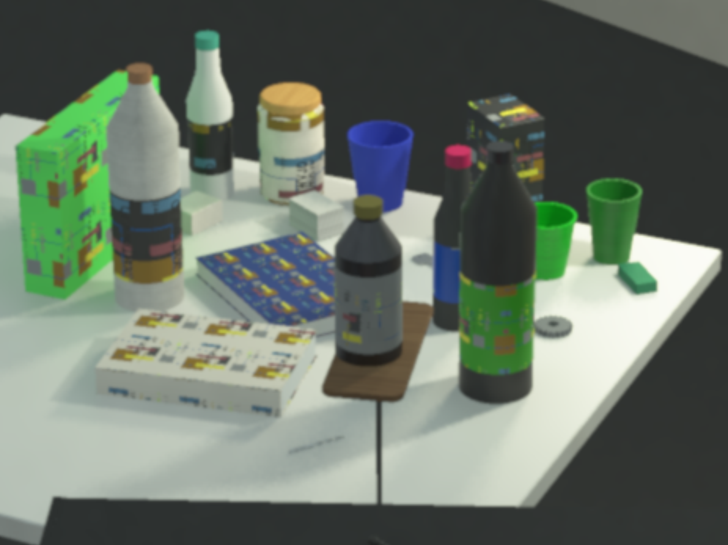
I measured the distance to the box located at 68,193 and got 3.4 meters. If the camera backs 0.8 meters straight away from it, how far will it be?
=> 4.2 meters
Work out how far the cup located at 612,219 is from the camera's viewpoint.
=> 3.49 meters
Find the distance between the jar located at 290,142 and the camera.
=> 3.64 meters
